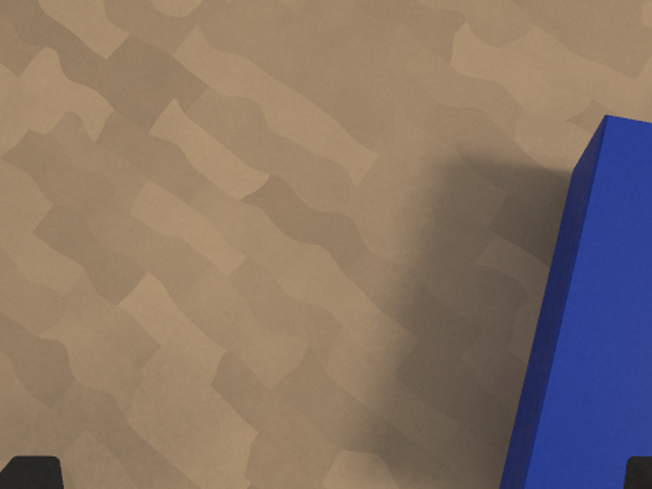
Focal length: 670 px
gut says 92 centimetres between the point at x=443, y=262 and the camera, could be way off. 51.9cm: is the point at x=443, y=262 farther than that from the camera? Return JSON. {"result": false}
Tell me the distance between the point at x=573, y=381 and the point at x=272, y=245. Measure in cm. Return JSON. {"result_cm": 11.4}
